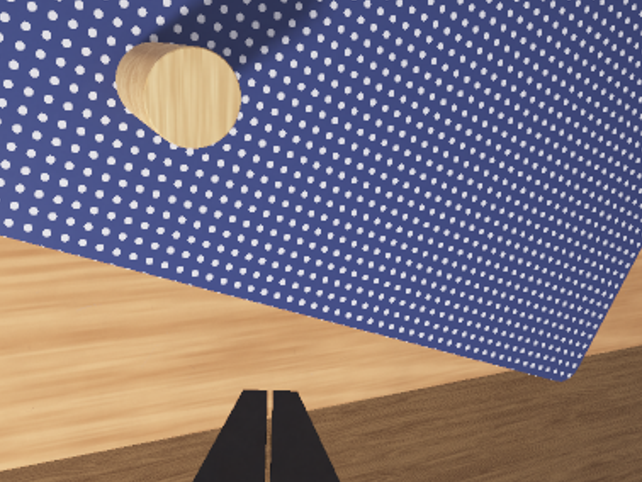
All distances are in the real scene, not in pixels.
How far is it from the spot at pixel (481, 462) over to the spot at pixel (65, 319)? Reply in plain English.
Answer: The 3D distance between the spot at pixel (481, 462) and the spot at pixel (65, 319) comes to 1.853 m.
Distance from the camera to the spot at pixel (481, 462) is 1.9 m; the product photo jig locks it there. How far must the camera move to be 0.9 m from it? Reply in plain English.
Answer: That would be 1 m.
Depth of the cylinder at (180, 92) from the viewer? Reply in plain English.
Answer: The distance between the lens and the cylinder at (180, 92) is 0.234 m.
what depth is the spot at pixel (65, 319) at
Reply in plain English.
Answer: The spot at pixel (65, 319) is at a depth of 0.322 m.
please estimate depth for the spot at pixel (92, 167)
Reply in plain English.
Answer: Measured from the camera, the spot at pixel (92, 167) is 0.305 m away.
